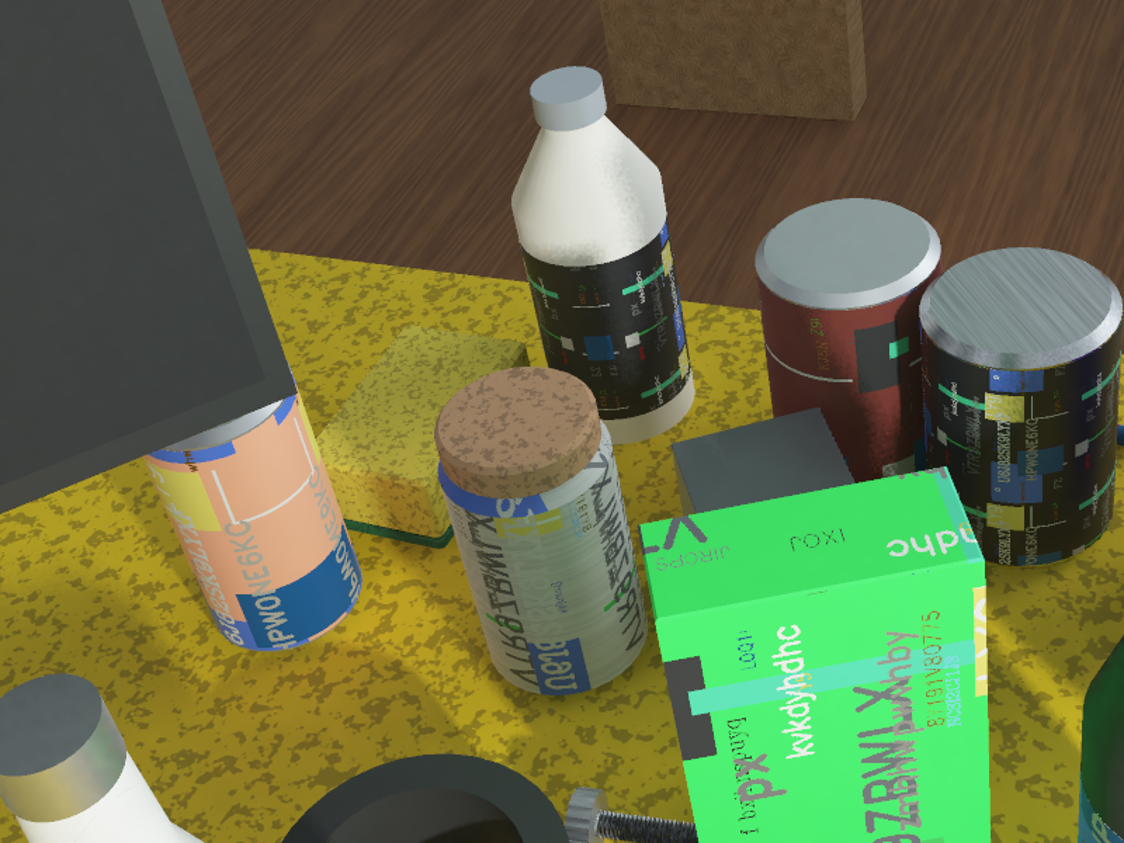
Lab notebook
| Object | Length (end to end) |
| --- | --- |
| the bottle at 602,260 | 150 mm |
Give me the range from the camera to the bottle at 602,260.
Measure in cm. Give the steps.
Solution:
Actual span: about 15.0 cm (from the question)
Edge pixels: (566, 68), (627, 443)
Apparent span = sqrt((627 - 566)^2 + (443 - 68)^2) = 380 px
Focal length: about 1720 px
Distance from the camera = focal length * actual span / apparent span = 1720 * 15.0 / 380 = 67.9 cm
